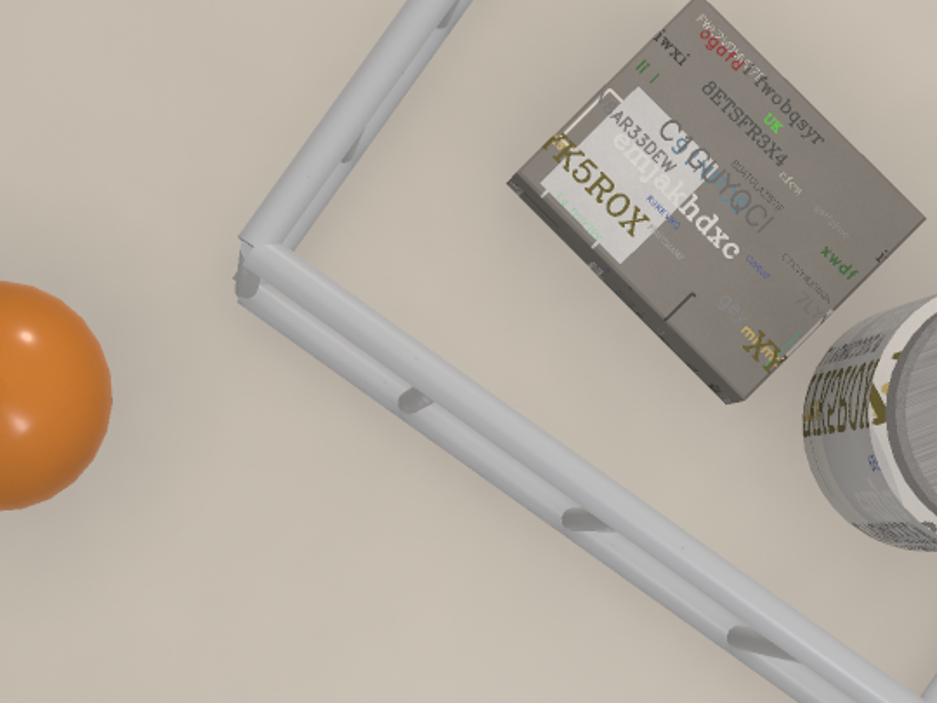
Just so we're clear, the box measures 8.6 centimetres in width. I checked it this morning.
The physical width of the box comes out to 8.6 centimetres.
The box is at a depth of 82.9 centimetres.
